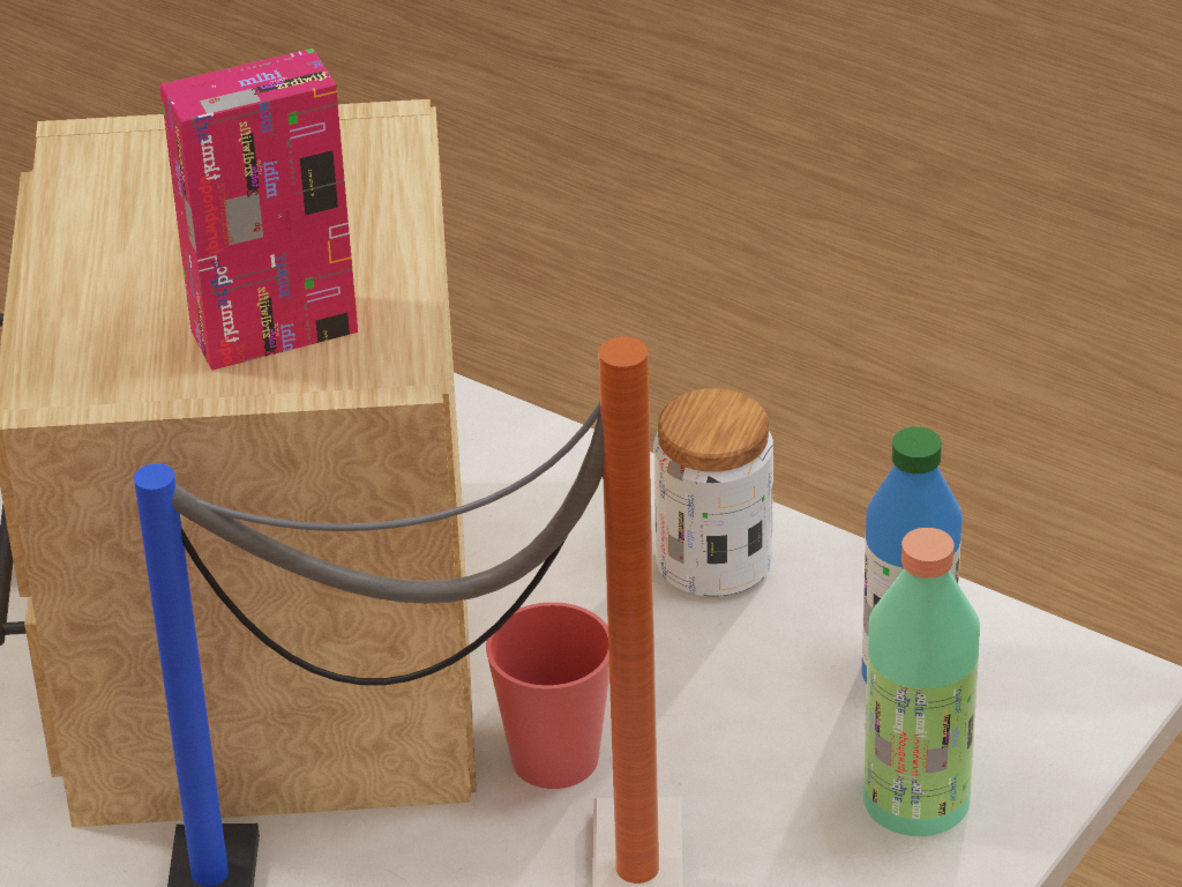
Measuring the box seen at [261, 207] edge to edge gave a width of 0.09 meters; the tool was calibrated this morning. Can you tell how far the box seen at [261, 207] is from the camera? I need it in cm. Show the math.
Physical size = 9.0 cm (from the question)
Edge pixels: (176, 220), (345, 198)
Apparent size = sqrt((345 - 176)^2 + (220 - 198)^2) = 170 px
Focal length: about 3440 px
Depth = focal length * physical size / apparent size = 3440 * 9.0 / 170 = 182.1 cm
